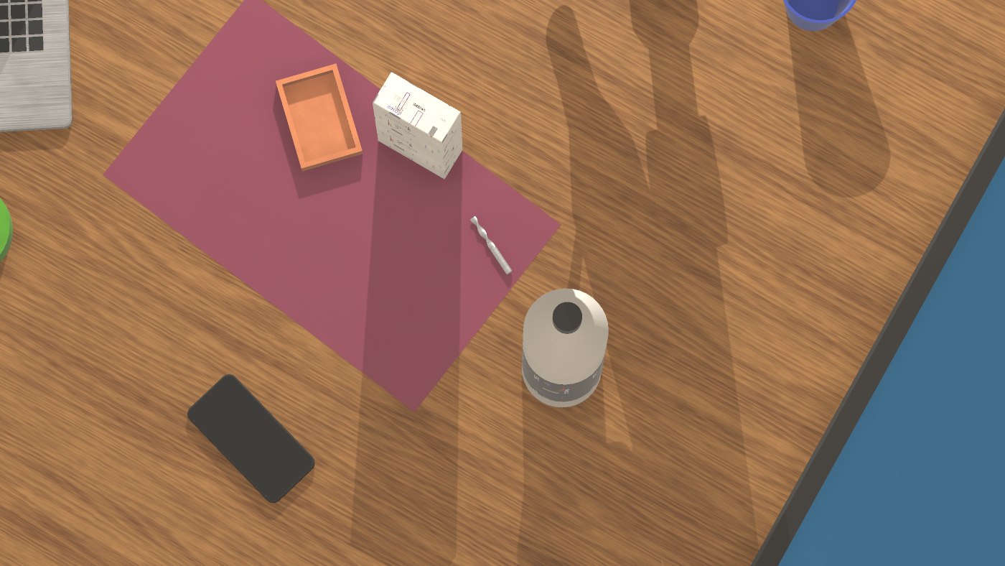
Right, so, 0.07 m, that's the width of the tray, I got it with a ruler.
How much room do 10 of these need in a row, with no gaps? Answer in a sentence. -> It works out to 0.7 m.
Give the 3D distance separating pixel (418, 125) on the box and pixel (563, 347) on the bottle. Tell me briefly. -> Straight line: 0.31 m.
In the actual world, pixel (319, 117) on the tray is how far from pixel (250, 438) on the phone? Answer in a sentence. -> I get 0.37 m.
